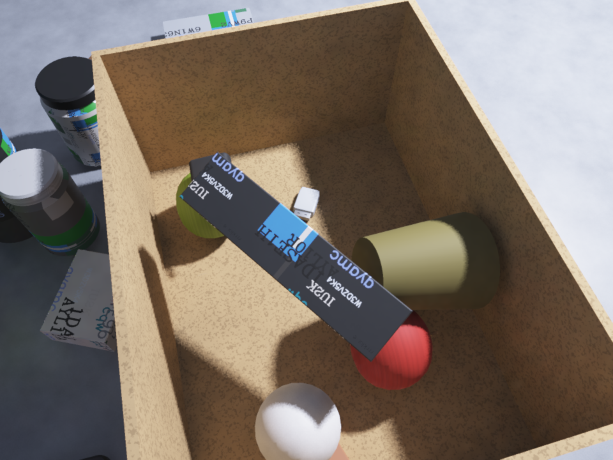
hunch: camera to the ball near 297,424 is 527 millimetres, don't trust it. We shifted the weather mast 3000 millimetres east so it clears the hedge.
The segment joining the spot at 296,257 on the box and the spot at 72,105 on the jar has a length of 305 millimetres.
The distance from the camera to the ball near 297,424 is 366 millimetres.
